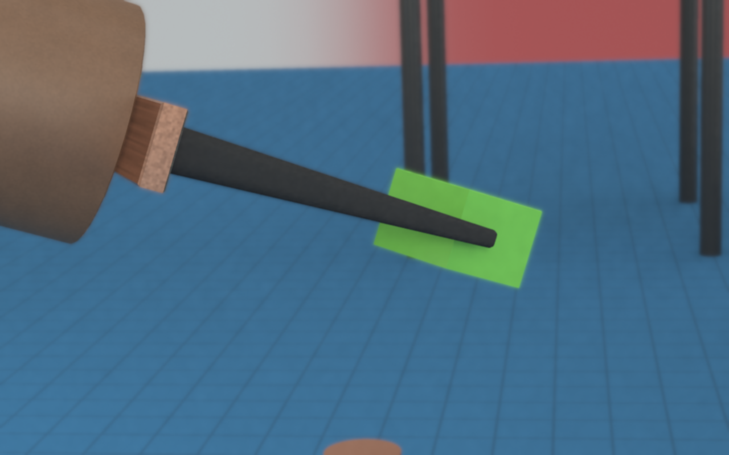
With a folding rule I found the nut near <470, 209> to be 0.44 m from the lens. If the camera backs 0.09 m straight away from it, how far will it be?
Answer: 0.53 m
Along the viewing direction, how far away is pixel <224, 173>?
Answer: Approx. 0.385 m
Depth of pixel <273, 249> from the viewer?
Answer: Approx. 2.466 m
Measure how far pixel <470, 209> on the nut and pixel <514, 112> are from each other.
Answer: Approx. 3.724 m
